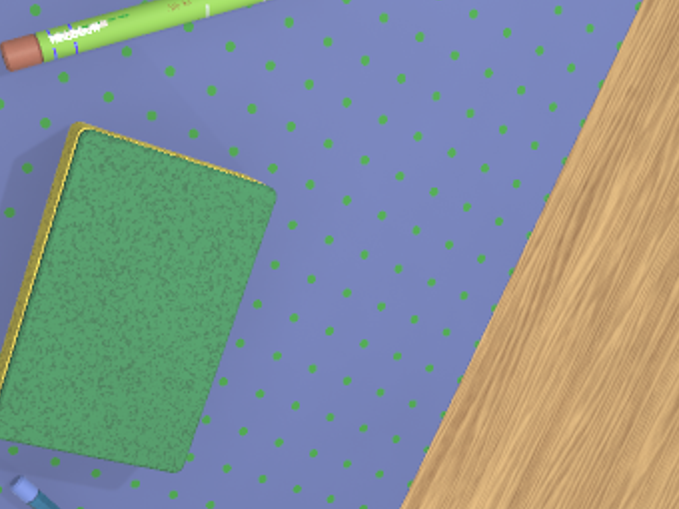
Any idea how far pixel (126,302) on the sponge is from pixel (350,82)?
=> From pixel (126,302) on the sponge to pixel (350,82) it is 12.2cm.
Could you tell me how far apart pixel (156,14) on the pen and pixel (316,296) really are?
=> In the real scene, pixel (156,14) on the pen and pixel (316,296) are separated by 12.8cm, point to point.
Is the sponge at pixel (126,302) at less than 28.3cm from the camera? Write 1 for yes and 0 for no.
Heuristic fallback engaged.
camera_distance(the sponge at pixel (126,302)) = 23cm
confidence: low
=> 0
